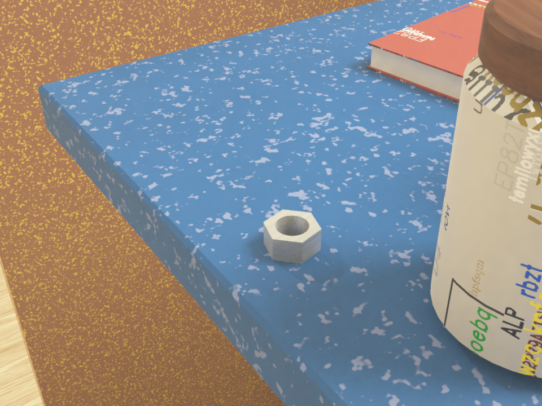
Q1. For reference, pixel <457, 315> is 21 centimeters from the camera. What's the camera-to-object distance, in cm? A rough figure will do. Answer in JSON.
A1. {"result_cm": 21}

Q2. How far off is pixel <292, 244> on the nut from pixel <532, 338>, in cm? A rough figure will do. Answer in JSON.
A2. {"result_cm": 9}

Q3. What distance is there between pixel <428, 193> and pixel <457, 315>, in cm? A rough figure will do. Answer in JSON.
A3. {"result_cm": 9}

